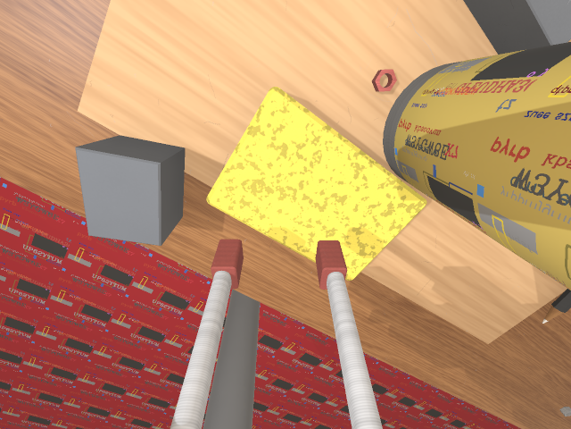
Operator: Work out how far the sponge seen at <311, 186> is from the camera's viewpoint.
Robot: 12.5 centimetres
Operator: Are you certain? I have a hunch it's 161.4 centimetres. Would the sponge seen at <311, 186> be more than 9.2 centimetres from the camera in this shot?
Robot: Yes
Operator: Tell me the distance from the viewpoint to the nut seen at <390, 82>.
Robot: 12.5 centimetres
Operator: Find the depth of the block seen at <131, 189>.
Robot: 11.1 centimetres
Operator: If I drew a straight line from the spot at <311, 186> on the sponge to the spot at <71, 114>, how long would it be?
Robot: 13.1 centimetres
